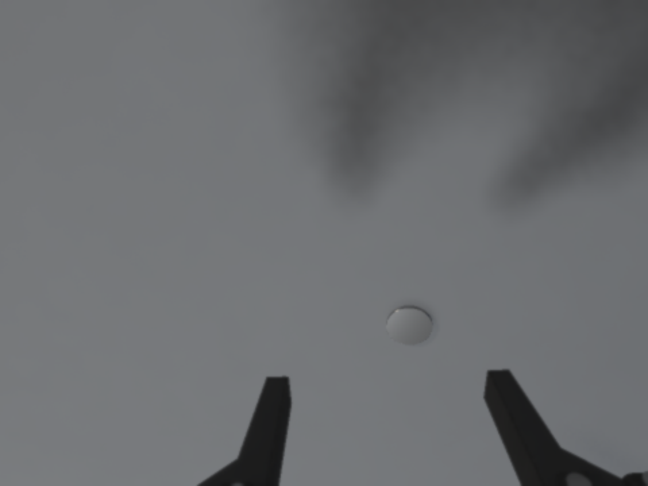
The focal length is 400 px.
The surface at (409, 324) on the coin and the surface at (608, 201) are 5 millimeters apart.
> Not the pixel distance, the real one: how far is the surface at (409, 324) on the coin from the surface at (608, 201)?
It looks closer to 95 millimeters, so I'd double-check that 5 millimeters.
